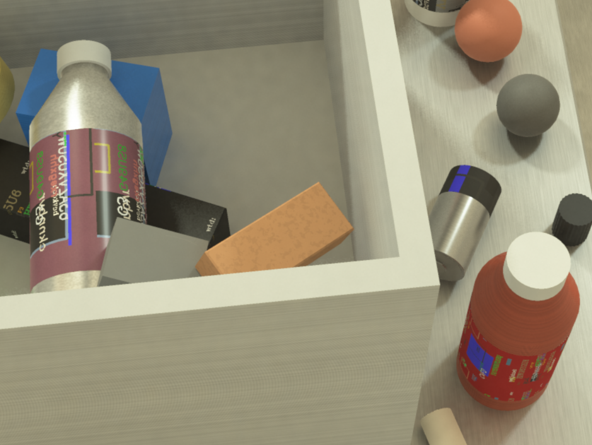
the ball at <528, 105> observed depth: 73 centimetres
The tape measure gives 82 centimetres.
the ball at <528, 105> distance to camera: 82 centimetres
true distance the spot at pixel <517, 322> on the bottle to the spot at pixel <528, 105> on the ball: 21 centimetres
